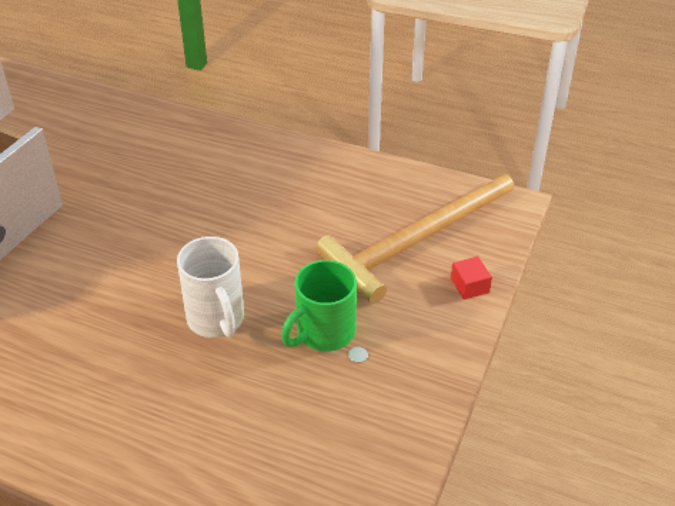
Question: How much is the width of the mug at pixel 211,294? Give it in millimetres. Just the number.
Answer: 67

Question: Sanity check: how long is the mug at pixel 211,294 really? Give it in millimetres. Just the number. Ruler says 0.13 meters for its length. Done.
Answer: 130

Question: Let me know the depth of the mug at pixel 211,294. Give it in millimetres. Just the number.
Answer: 1170

